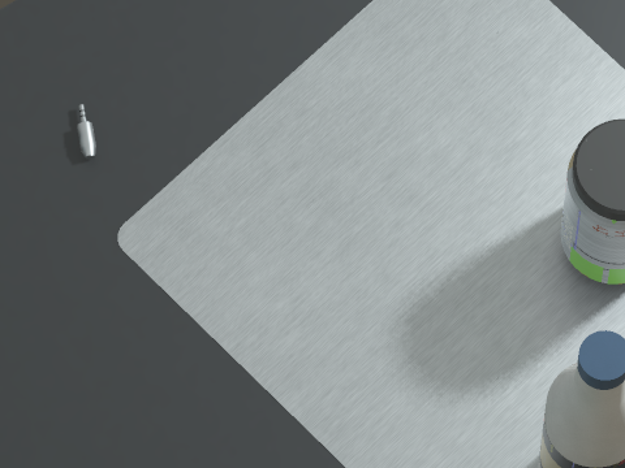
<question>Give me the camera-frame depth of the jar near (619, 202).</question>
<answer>About 8.1ft.</answer>
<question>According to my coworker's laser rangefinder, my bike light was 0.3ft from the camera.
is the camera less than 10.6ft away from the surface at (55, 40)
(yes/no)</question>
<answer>Yes.</answer>
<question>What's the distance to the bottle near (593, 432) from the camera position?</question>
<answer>About 7.8ft.</answer>
